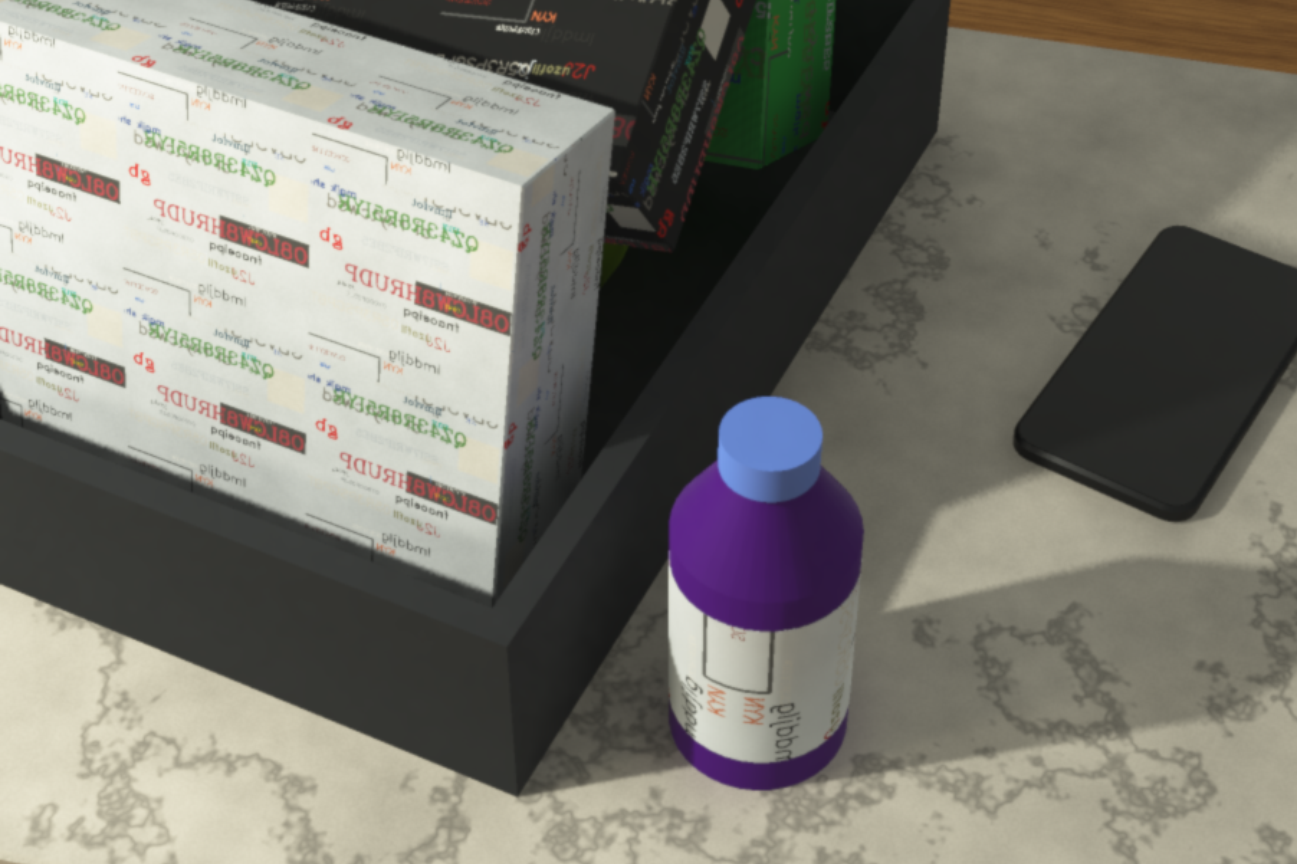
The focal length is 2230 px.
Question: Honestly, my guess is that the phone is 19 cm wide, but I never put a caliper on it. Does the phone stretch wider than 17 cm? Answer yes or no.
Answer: no

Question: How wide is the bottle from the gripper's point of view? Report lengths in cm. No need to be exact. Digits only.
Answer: 6

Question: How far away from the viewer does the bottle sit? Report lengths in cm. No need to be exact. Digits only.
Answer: 65

